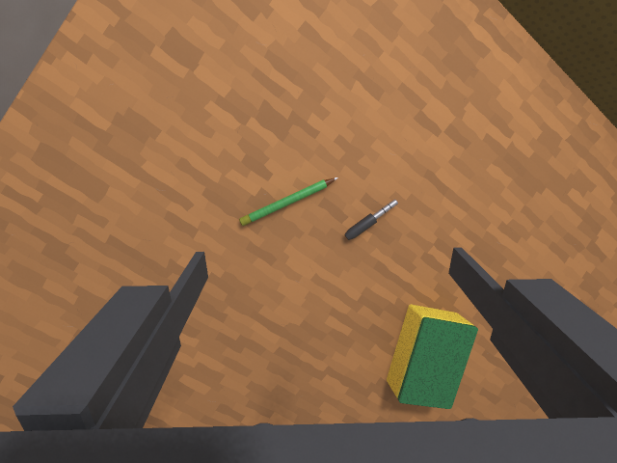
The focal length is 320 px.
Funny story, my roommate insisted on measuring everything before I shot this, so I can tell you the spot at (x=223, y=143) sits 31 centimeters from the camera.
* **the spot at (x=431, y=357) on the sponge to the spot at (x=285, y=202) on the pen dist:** 22 centimeters
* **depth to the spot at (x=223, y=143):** 31 centimeters
